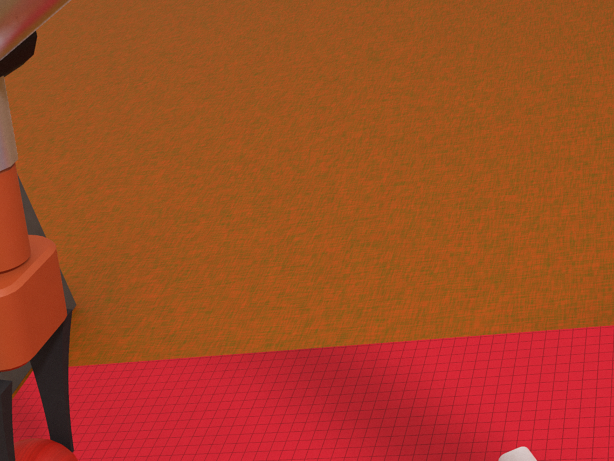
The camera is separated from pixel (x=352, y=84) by 140.1 inches.
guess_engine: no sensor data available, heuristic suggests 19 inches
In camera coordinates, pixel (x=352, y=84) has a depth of 140.1 inches.
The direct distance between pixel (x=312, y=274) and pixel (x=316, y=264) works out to 1.6 inches.
